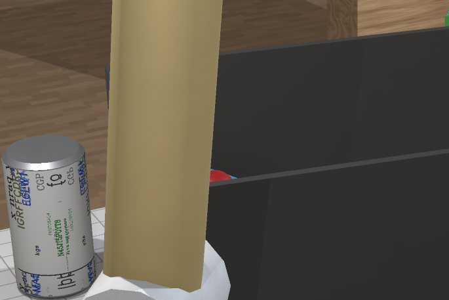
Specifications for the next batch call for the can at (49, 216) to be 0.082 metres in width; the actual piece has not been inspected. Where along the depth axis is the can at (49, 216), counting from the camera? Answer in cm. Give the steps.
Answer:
Physical size ≈ 6.5 cm
Edges: (9, 221), (89, 212)
Apparent size = √((89 − 9)² + (221 − 212)²) = 81 px
Focal length ≈ 1450 px
Depth = focal length × physical size ÷ apparent size = 1450 × 6.5 ÷ 81 = 116.4 cm
